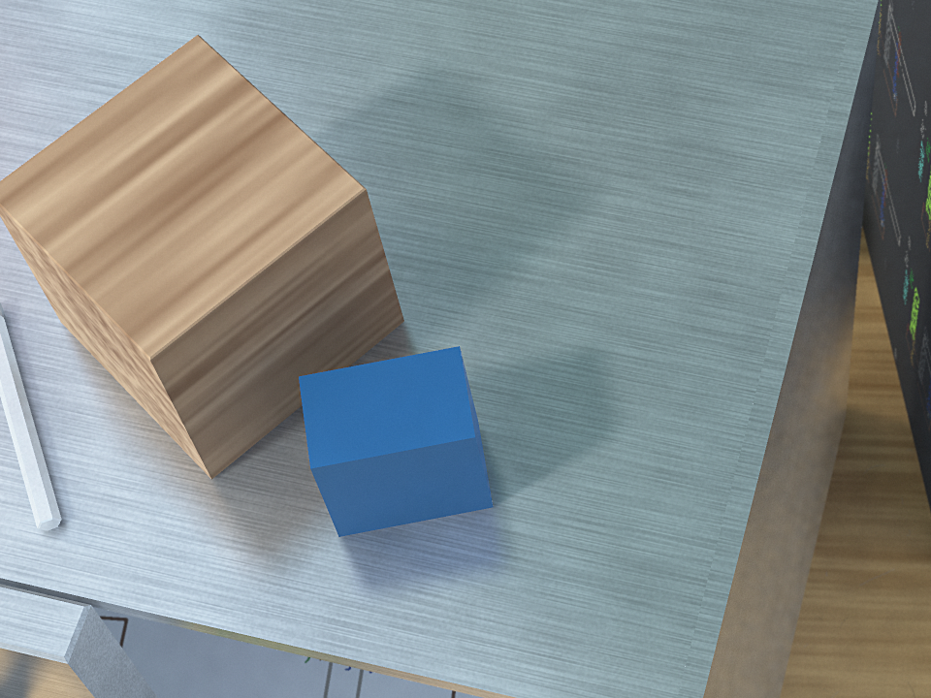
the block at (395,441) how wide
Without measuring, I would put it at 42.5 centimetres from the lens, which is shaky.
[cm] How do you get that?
Depth ≈ 44.8 cm
Edge pixels: (309, 458), (478, 426)
Span in pixels = √((478 − 309)² + (458 − 426)²) = 172 px
Focal length ≈ 2160 px
Physical span = depth × span in pixels / focal length = 44.8 × 172 / 2160 = 3.6 cm
